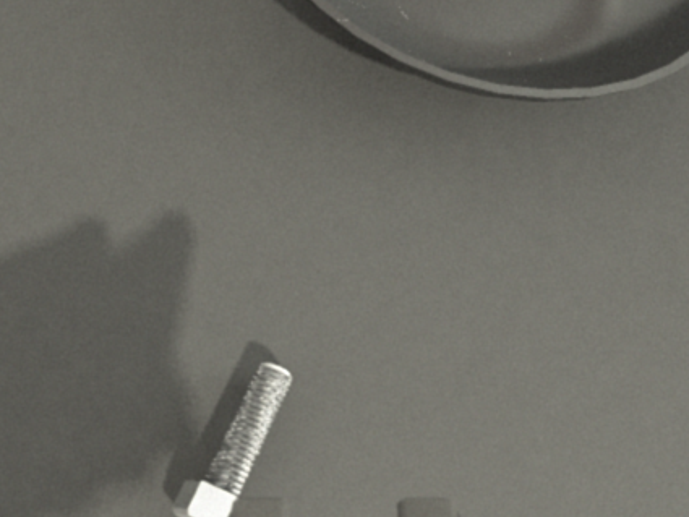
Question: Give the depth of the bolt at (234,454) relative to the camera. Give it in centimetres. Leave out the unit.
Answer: 22.8

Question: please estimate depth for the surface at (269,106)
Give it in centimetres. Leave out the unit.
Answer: 29.3

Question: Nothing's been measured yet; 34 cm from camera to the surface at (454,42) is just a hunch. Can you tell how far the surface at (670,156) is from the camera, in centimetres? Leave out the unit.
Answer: 31

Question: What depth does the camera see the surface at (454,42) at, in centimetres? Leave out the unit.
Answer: 31.3

